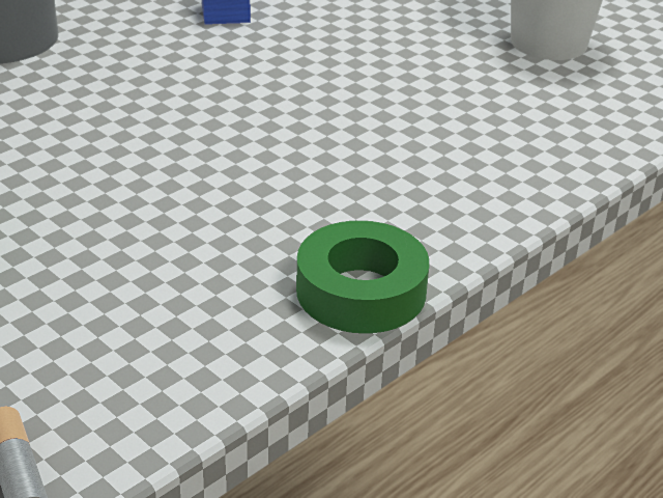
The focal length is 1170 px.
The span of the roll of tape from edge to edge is 5.8 cm.
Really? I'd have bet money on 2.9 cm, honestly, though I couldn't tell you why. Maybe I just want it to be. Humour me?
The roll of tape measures 5.8 cm across.
